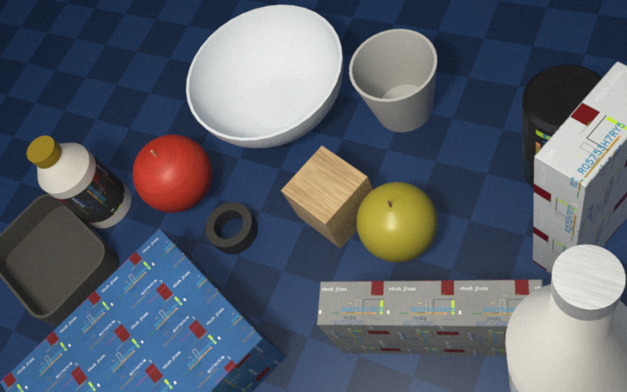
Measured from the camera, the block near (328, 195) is 63.5 cm away.
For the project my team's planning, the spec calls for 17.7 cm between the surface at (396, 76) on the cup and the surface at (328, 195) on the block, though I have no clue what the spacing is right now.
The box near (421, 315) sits 52.7 cm from the camera.
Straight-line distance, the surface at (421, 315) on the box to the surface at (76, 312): 32.5 cm.
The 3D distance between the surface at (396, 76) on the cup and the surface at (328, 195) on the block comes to 17.1 cm.
